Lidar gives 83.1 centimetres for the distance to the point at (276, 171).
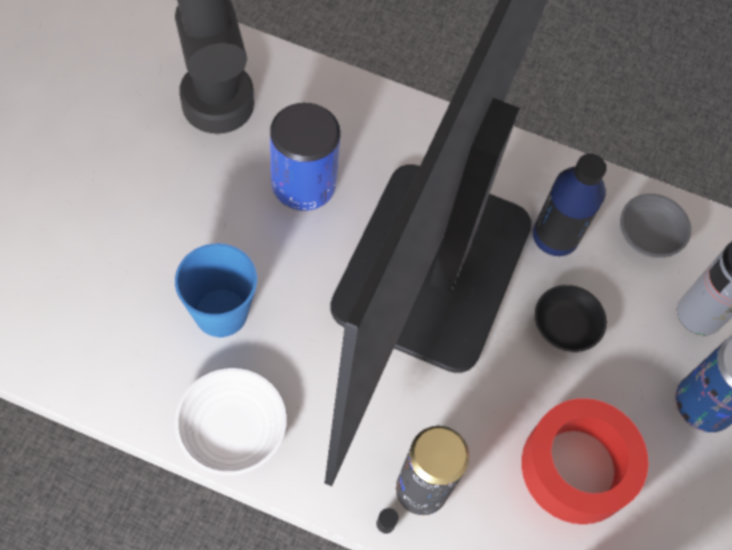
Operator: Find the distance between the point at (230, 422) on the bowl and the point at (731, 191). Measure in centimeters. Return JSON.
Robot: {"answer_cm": 118.3}
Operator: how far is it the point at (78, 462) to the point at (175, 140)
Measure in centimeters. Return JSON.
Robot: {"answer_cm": 67.4}
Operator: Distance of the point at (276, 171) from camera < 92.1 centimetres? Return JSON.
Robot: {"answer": true}
